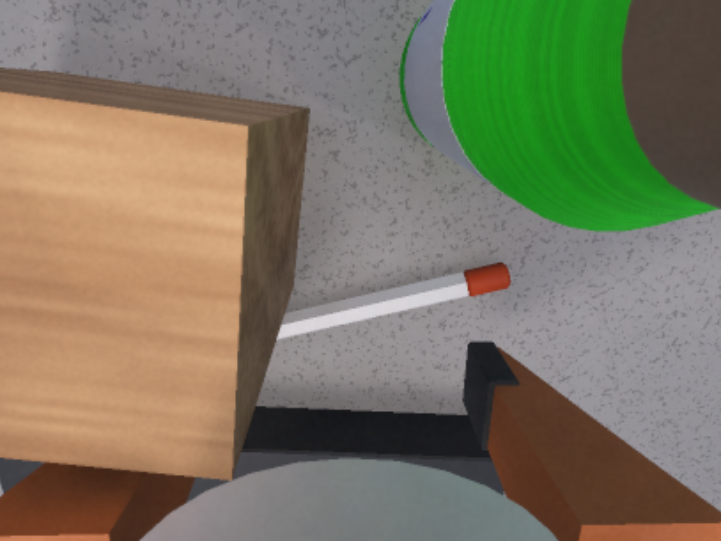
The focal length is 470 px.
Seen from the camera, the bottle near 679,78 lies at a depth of 32 mm.
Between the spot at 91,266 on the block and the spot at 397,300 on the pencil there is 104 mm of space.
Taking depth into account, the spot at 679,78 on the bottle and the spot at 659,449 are 205 mm apart.
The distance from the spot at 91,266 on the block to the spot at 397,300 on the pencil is 104 mm.
